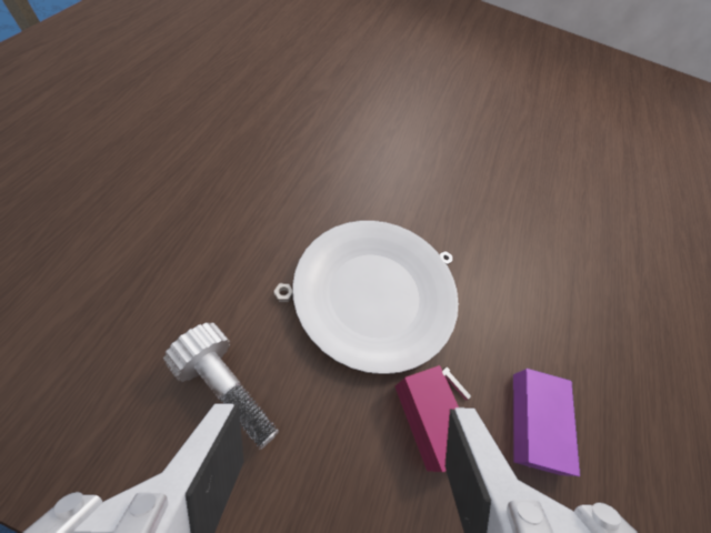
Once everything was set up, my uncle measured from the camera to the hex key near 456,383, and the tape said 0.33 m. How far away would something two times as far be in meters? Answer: 0.66 m.
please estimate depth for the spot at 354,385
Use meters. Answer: 0.321 m.
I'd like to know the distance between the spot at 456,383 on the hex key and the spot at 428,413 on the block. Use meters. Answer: 0.06 m.
